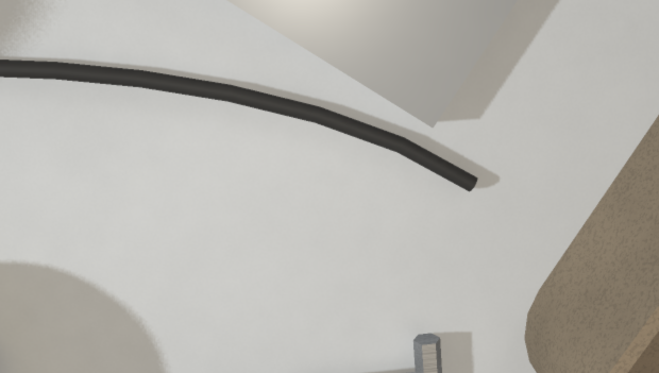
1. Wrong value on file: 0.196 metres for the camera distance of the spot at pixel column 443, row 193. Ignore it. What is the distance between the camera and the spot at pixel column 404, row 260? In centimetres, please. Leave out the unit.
24.7
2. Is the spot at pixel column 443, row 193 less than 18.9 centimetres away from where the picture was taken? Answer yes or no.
no
